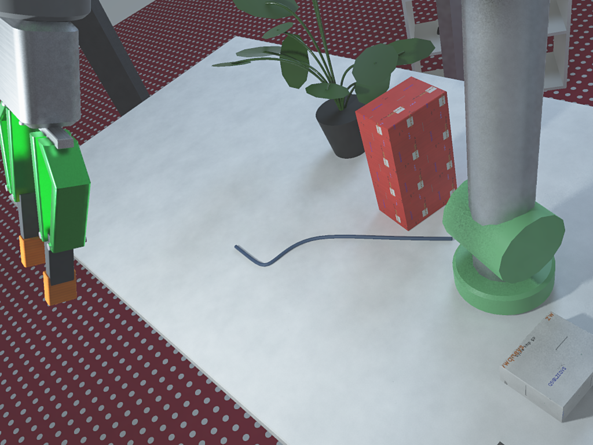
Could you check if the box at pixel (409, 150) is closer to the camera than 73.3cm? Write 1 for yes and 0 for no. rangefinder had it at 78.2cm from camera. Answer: 0
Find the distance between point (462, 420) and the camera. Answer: 64cm
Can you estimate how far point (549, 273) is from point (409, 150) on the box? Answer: 24.8cm
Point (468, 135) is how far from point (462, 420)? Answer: 32.9cm
